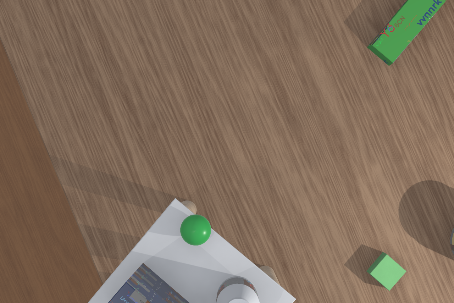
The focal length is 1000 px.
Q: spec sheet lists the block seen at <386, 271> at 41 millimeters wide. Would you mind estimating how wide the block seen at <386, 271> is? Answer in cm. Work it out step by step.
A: True size ≈ 4.1 cm, as given
Answer: 4.1 cm
